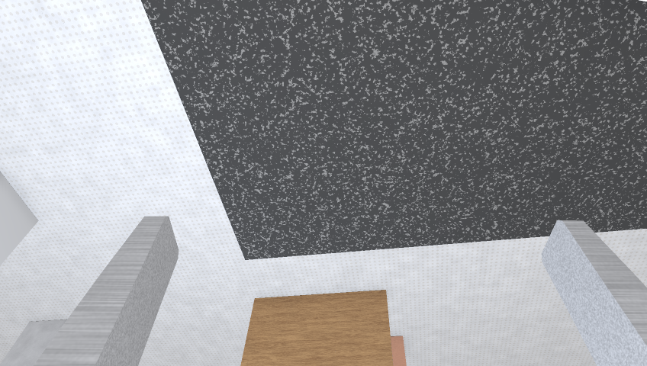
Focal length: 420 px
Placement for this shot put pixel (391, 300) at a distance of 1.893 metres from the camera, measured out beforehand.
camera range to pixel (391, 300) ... 1.893 metres
